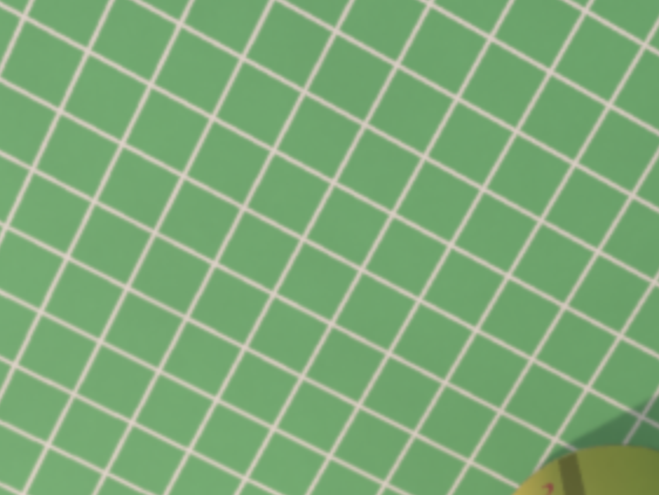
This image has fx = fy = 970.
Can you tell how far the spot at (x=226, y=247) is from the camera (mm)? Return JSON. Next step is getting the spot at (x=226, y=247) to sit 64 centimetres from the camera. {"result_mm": 249}
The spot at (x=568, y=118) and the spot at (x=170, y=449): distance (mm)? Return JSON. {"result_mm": 135}
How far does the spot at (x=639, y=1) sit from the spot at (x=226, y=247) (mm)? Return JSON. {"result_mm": 117}
